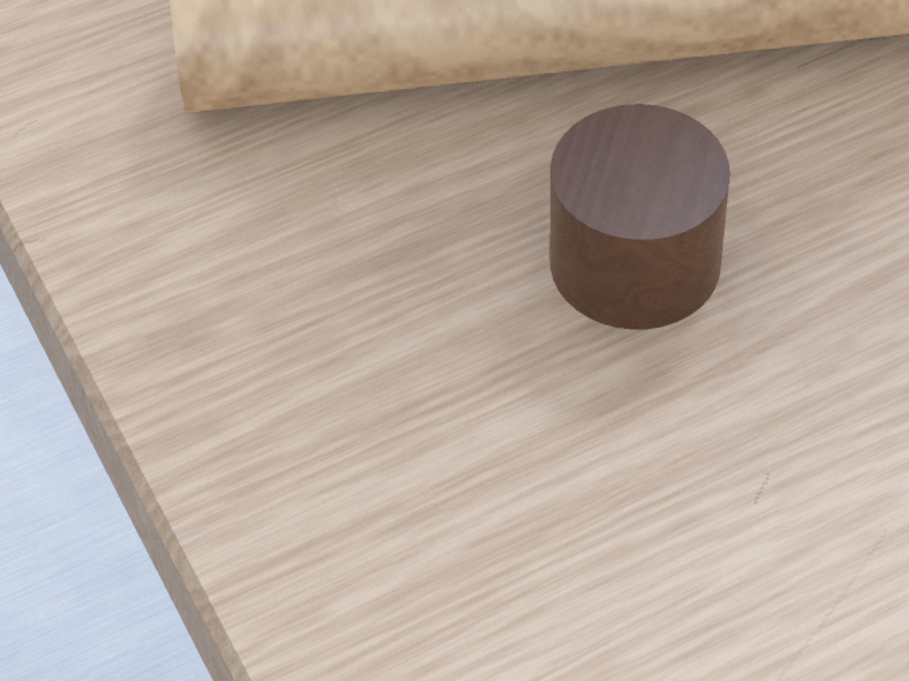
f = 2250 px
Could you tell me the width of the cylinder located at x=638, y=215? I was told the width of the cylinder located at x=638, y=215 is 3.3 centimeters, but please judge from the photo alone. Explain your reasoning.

Depth: about 37.8 cm
Edge pixels: (550, 217), (724, 217)
Apparent size = 724 - 550 = 174 px
Actual size = depth * apparent size / focal length = 37.8 * 174 / 2250 = 2.9 cm
